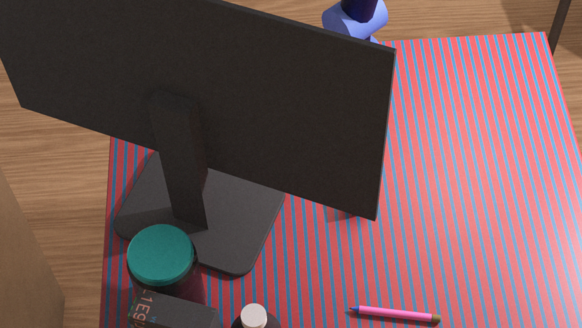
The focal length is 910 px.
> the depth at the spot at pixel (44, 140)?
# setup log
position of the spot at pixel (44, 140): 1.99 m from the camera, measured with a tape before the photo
1.99 m
